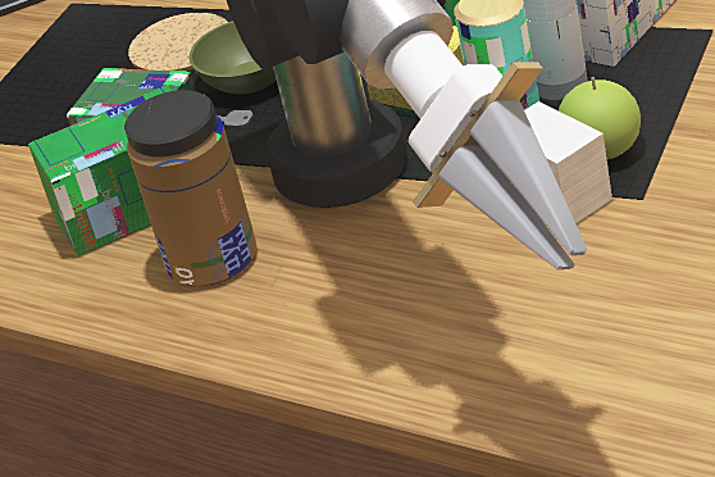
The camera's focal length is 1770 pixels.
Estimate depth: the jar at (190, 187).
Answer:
1.3 m.
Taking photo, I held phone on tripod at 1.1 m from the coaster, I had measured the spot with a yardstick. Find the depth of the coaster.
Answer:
1.1 m.
